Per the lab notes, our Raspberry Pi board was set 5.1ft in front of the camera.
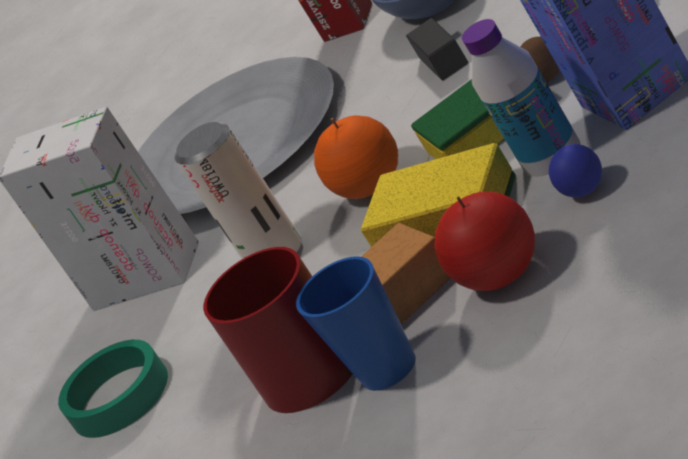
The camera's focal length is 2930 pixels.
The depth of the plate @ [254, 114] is 9ft.
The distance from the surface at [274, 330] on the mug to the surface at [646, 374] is 1ft.
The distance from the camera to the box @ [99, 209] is 8.3ft.
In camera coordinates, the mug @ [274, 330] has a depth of 7.4ft.
